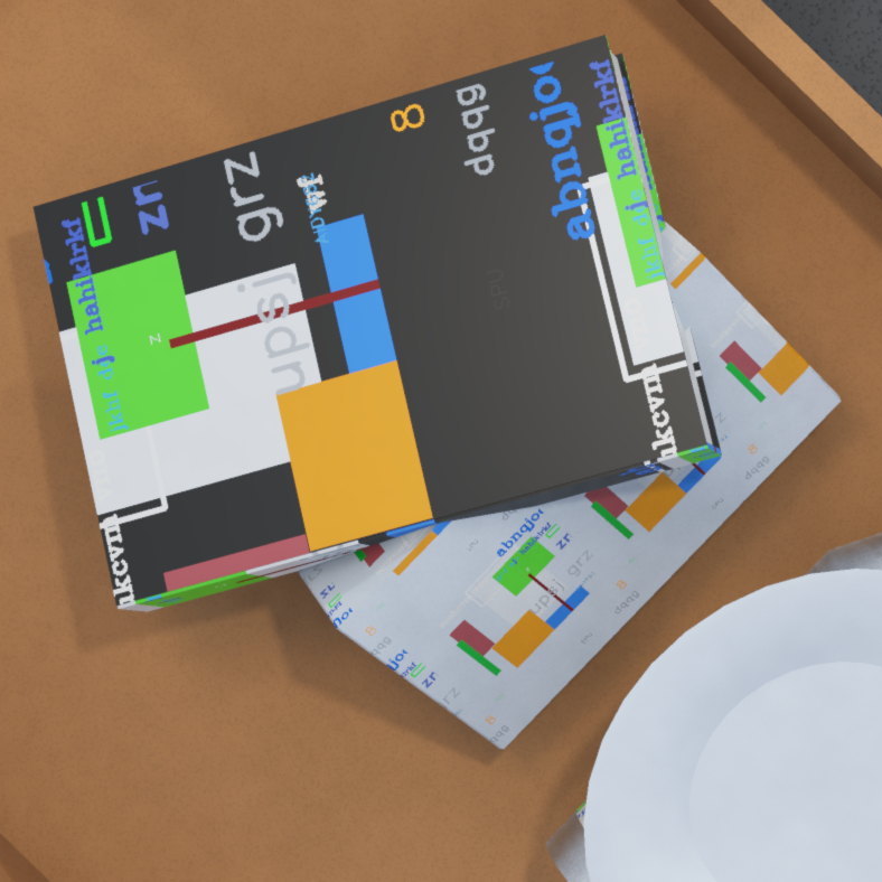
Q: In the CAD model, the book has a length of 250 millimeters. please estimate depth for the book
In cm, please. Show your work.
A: Physical size ≈ 25.0 cm (from the question)
Endpoints: (75, 404), (661, 245)
Apparent size = √((661 − 75)² + (404 − 245)²) = 607 px
Focal length ≈ 2570 px
Depth = focal length × physical size ÷ apparent size = 2570 × 25.0 ÷ 607 = 105.8 cm
